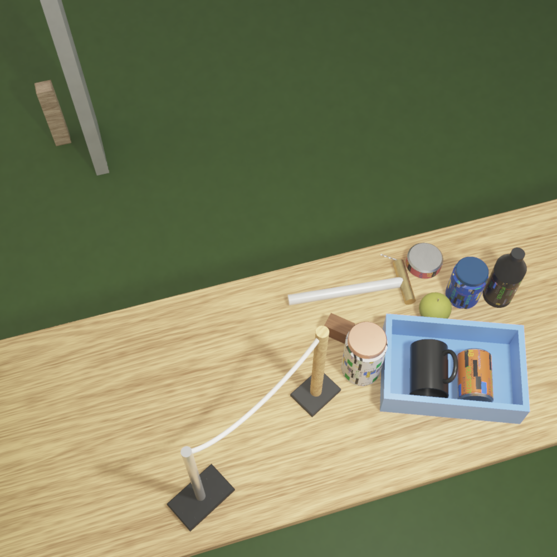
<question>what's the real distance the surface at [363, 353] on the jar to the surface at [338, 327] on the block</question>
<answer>Roughly 16 cm.</answer>
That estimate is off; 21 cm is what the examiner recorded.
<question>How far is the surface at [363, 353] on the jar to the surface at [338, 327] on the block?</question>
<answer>21 cm</answer>
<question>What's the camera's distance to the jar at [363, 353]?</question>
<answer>That's 204 cm.</answer>
